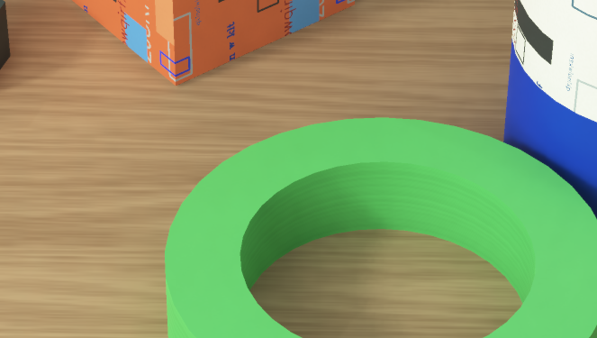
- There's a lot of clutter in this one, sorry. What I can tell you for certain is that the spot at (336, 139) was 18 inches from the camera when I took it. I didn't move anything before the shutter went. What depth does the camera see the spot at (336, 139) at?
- 18 inches.
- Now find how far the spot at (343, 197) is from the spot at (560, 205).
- 1.8 inches.
